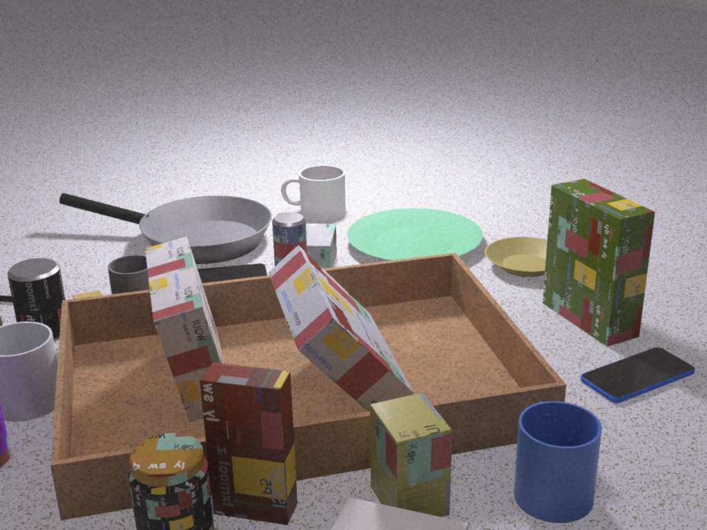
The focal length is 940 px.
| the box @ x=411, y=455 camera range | 98.8 centimetres |
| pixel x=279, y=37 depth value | 335.9 centimetres |
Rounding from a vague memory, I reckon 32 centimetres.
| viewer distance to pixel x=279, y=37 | 335.9 centimetres |
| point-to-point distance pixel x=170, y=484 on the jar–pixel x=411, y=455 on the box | 24.8 centimetres |
